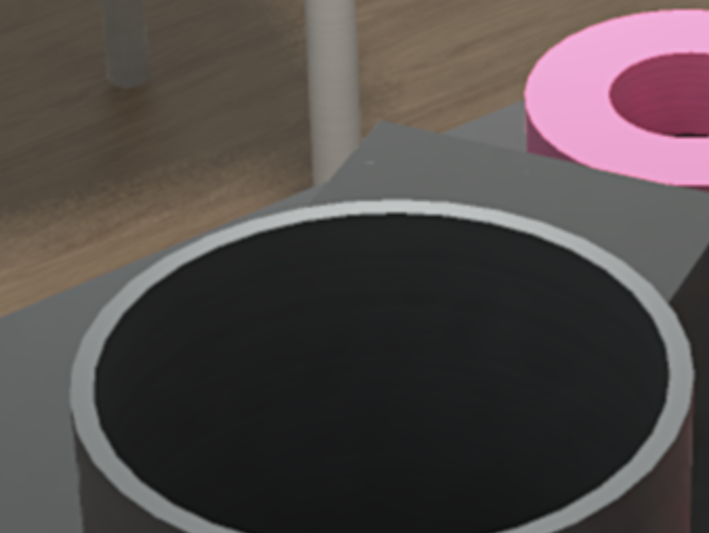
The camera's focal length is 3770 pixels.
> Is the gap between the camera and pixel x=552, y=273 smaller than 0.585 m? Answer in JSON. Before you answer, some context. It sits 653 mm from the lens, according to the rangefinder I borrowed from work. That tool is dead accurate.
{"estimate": false}
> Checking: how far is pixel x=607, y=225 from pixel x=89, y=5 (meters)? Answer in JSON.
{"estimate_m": 2.403}
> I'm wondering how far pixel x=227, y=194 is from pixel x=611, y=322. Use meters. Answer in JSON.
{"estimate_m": 2.303}
